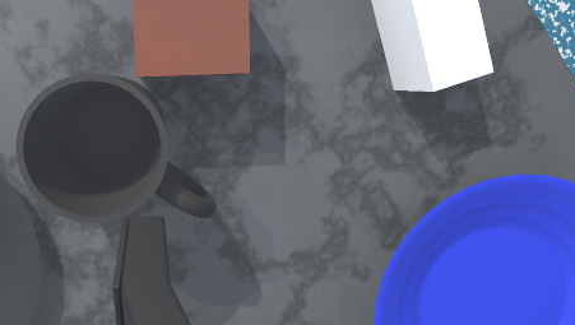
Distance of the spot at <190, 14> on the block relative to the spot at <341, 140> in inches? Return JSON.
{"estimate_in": 5.3}
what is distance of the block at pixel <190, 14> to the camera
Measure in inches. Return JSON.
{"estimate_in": 9.4}
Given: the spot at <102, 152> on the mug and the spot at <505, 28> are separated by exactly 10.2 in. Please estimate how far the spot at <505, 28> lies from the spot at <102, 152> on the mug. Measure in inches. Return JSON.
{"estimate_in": 10.2}
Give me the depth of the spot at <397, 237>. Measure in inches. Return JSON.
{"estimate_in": 13.6}
